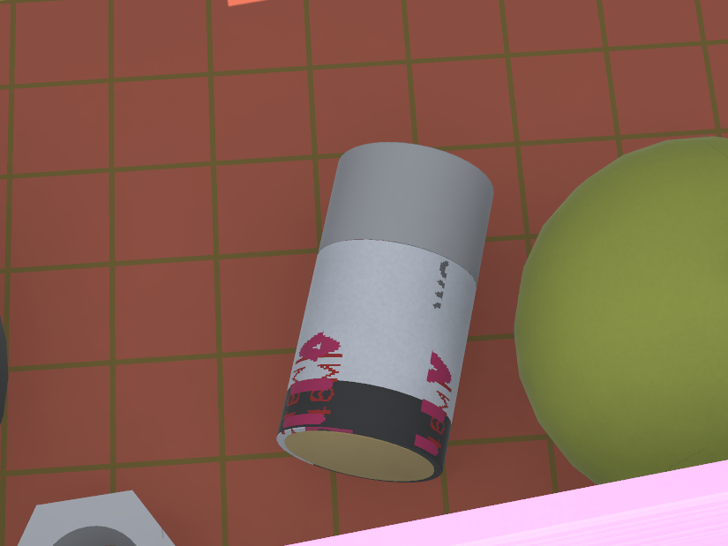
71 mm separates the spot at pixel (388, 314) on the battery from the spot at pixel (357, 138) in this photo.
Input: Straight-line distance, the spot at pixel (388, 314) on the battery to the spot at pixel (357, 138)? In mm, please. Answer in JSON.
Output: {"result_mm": 71}
